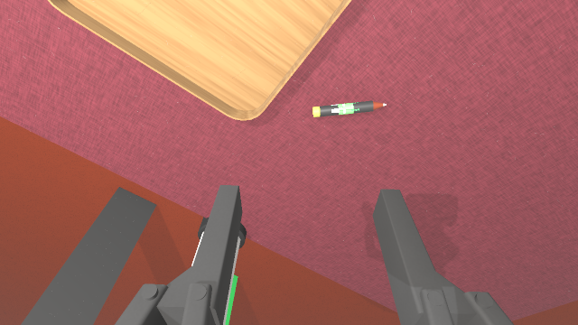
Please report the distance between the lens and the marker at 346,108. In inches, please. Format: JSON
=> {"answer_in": 15}
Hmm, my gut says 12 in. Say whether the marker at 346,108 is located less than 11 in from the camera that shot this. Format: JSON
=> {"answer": false}
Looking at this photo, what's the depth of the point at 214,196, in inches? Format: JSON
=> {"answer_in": 20}
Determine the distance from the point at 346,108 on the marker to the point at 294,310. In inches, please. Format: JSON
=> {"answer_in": 81}
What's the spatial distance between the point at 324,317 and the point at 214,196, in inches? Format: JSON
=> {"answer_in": 78}
